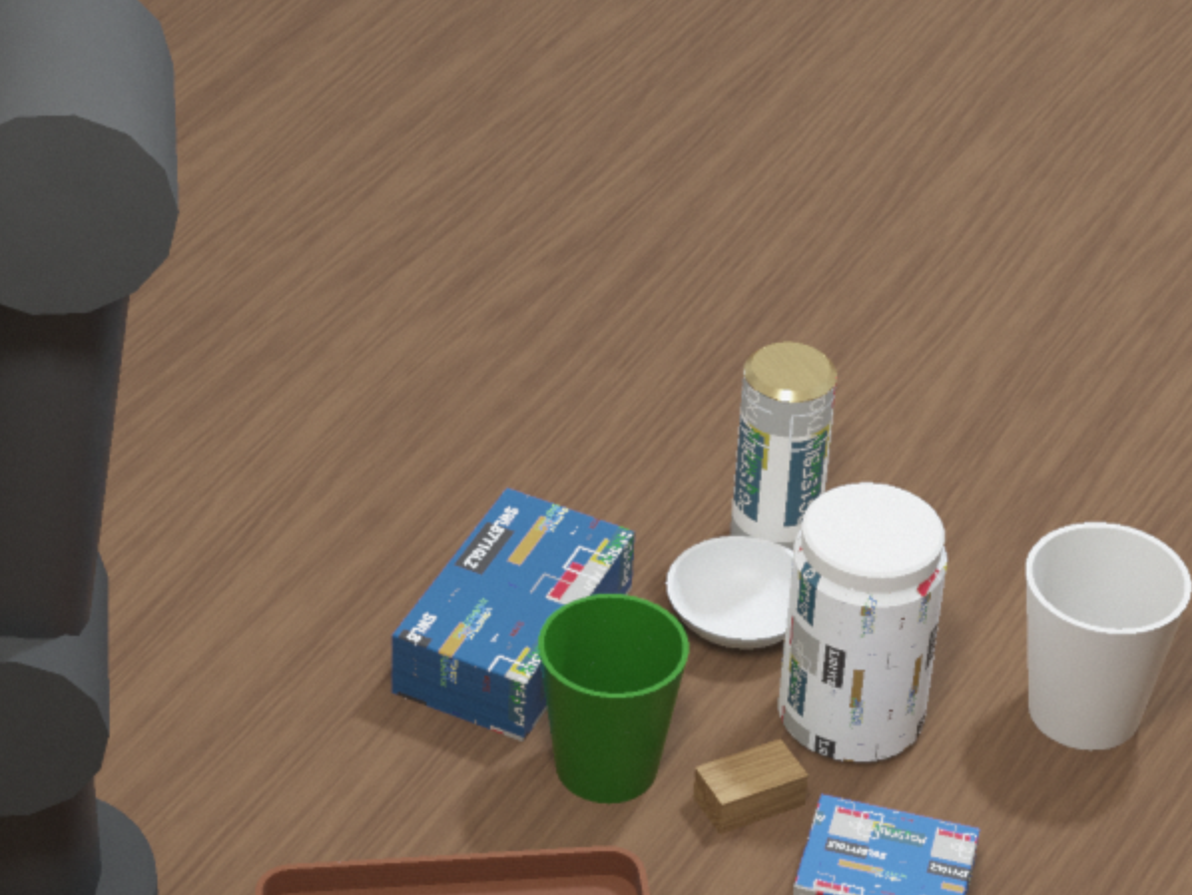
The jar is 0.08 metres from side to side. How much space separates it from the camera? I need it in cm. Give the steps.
True size = 8.0 cm (your figure)
Endpoints: (788, 613), (936, 631)
Size in the image = √((936 - 788)² + (631 - 613)²) = 149 px
Focal length ≈ 3290 px
Distance from the camera = focal length · true size / size in the image = 3290 · 8.0 / 149 = 176.6 cm
